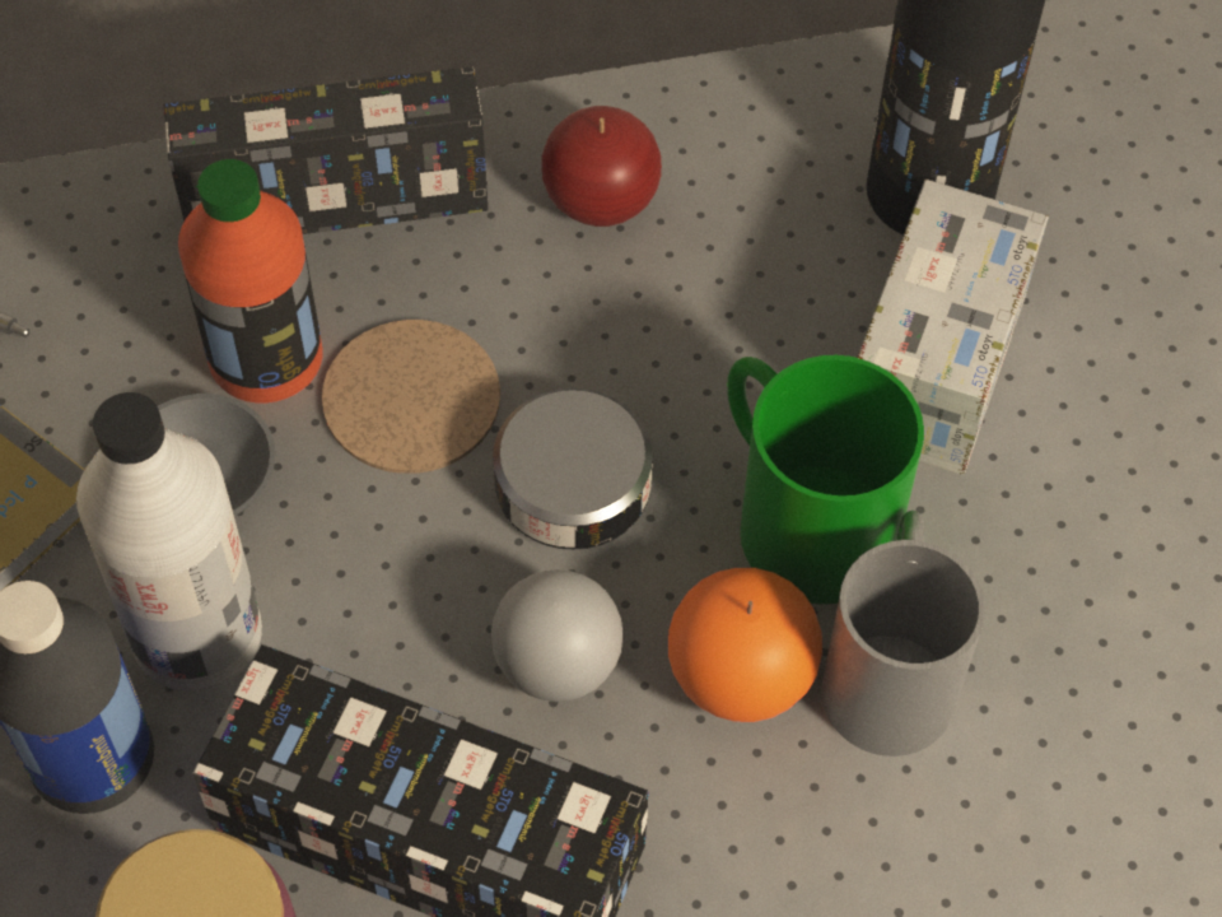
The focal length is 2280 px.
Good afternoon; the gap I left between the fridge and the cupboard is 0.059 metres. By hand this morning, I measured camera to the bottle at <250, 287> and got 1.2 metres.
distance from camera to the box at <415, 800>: 1.094 metres.
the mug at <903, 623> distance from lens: 1.206 metres.
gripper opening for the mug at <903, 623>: 0.069 metres.
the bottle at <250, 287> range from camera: 1.2 metres.
